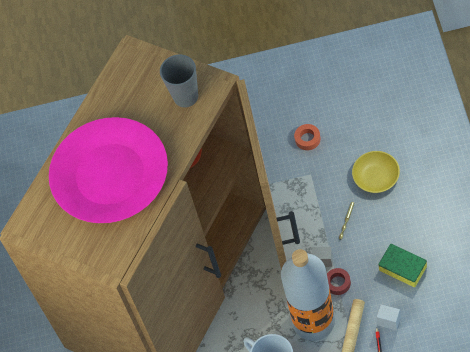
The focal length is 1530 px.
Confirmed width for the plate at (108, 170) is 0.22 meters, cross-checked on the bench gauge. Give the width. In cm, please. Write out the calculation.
Actual size ≈ 22.0 cm (from the question)
Answer: 22.0 cm
